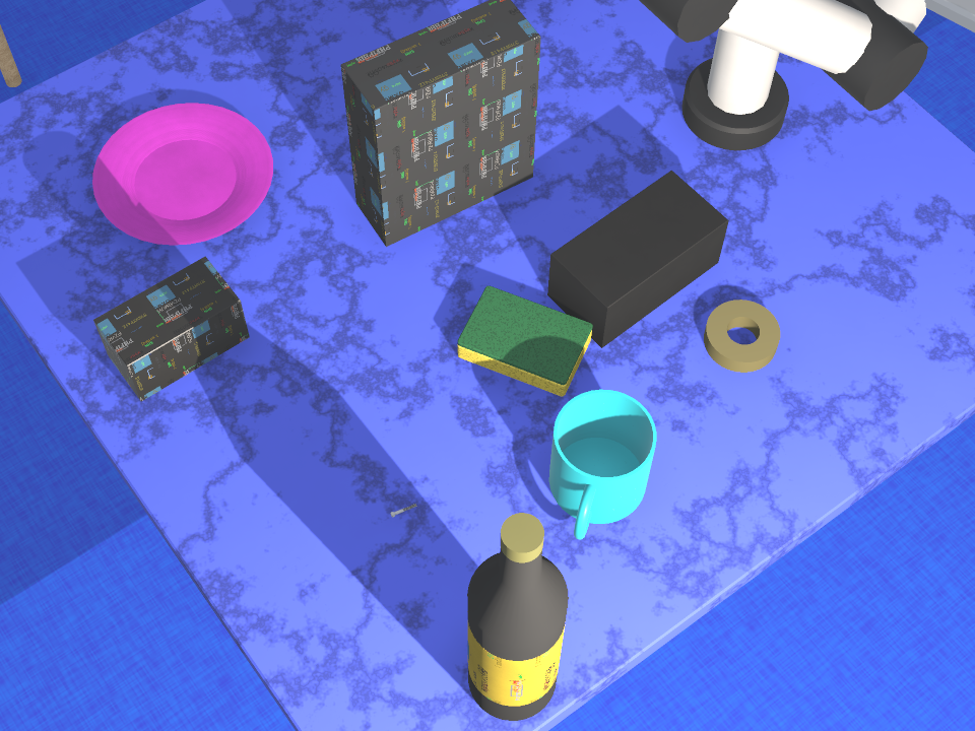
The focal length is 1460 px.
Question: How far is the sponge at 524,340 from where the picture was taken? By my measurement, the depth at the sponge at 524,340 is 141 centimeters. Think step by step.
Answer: Distance from the camera ≈ 141.0 cm (given)
No estimate is needed, so the answer is 141.0 cm.
